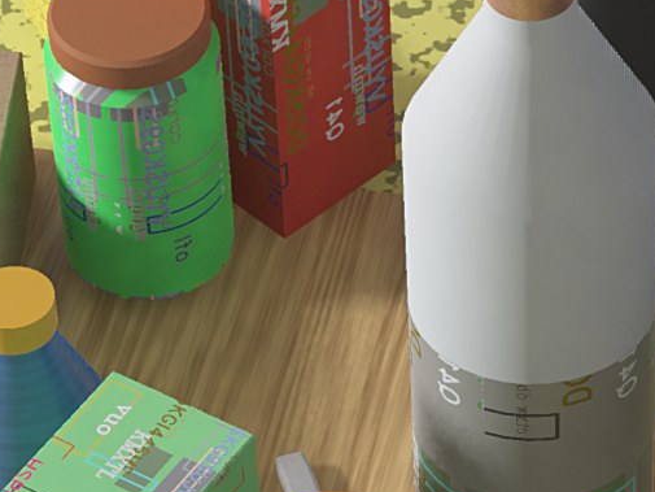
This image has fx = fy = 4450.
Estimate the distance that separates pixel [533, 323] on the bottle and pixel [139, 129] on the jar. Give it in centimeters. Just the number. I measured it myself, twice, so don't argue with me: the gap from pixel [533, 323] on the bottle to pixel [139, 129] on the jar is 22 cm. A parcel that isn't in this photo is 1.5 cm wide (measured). 22
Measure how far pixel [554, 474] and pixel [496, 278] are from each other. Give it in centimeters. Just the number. 8
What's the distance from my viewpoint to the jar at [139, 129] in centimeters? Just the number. 146
